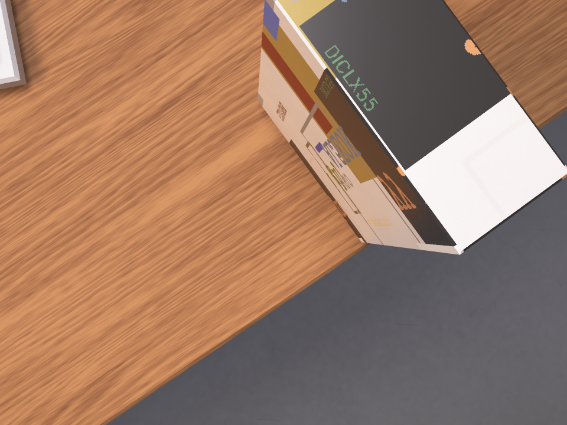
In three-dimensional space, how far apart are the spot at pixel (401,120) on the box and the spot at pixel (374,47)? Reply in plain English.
Straight-line distance, the spot at pixel (401,120) on the box to the spot at pixel (374,47): 22 millimetres.

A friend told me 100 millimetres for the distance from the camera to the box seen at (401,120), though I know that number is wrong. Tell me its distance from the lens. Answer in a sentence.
The camera is separated from the box seen at (401,120) by 197 millimetres.

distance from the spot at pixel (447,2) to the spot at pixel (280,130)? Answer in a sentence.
The straight-line distance between the spot at pixel (447,2) and the spot at pixel (280,130) is 111 millimetres.

